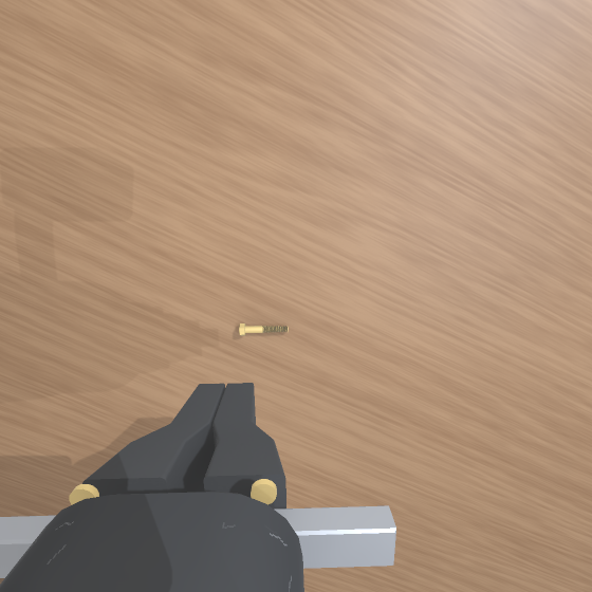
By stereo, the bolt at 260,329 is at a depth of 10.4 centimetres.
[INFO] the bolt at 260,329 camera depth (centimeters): 10.4
